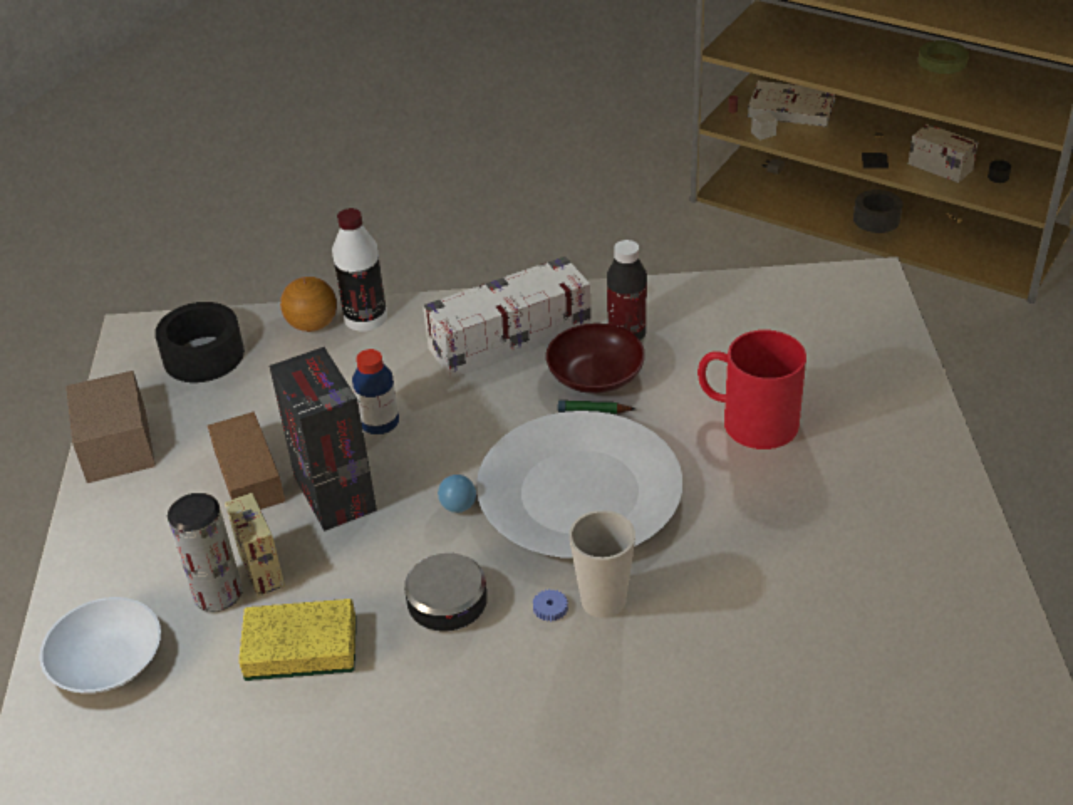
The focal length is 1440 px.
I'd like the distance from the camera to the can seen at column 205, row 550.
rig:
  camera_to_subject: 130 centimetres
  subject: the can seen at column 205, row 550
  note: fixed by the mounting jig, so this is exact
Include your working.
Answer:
Distance ~ 130.0 cm (from the question)
There's nothing to calculate: the depth is 130.0 cm.
